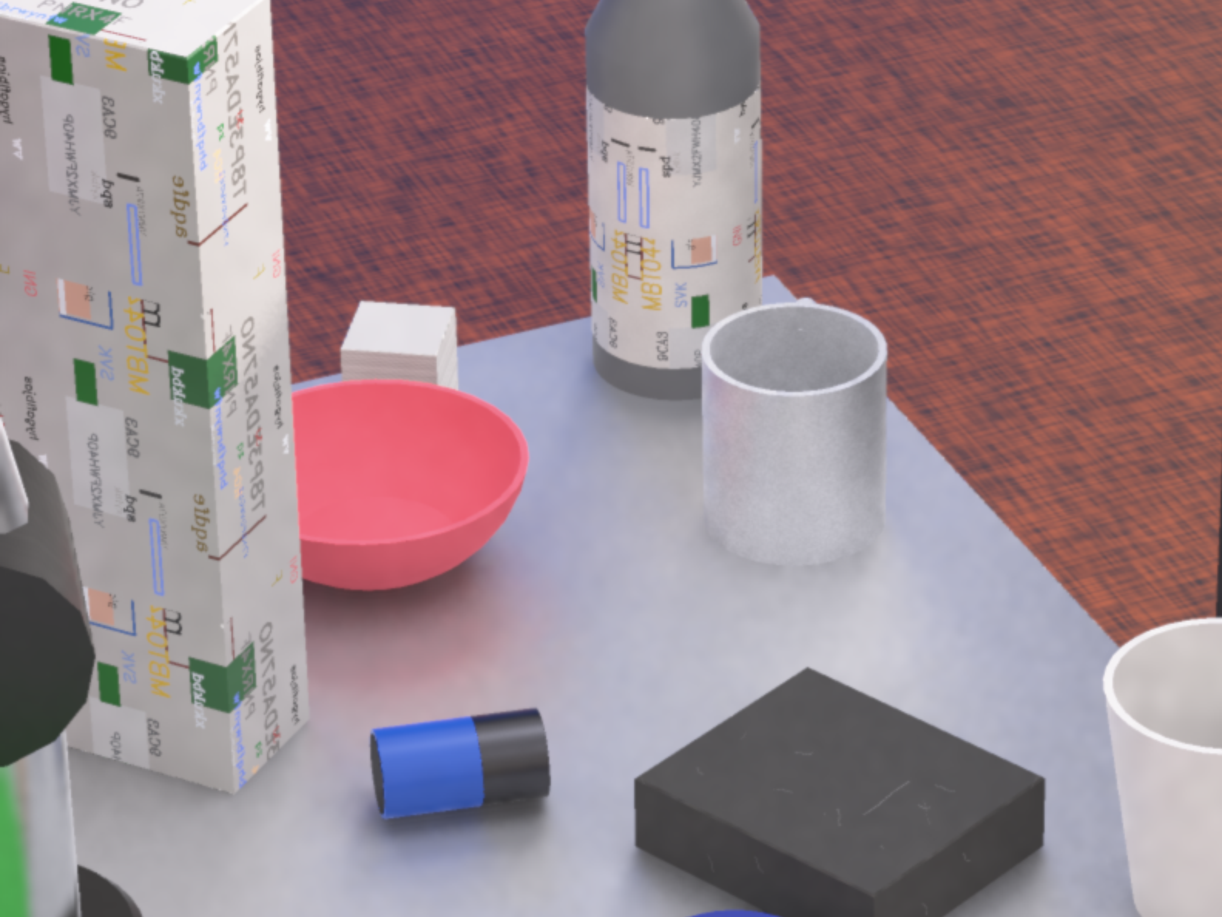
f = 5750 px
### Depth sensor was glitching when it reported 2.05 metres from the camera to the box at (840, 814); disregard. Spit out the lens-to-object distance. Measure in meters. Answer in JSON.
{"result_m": 2.03}

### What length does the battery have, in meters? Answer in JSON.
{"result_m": 0.06}

